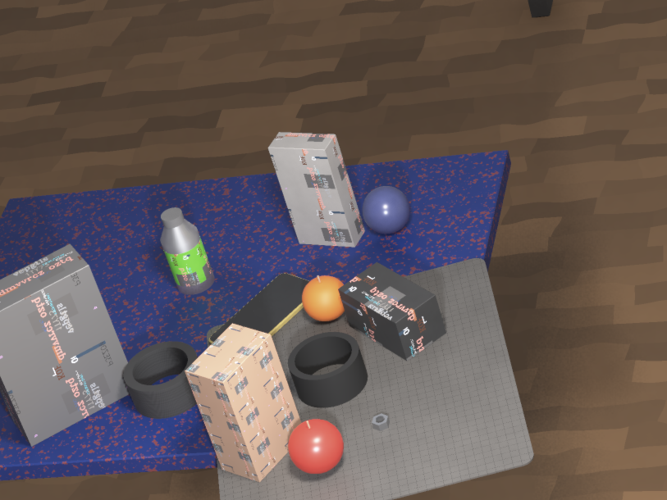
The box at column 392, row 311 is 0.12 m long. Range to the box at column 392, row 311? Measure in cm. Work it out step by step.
Physical span ≈ 12.0 cm (your figure)
Edges: (346, 282), (437, 338)
Span in the image = √((437 − 346)² + (338 − 282)²) = 107 px
Focal length ≈ 2320 px
Distance = focal length × physical span / span in the image = 2320 × 12.0 / 107 = 260.2 cm
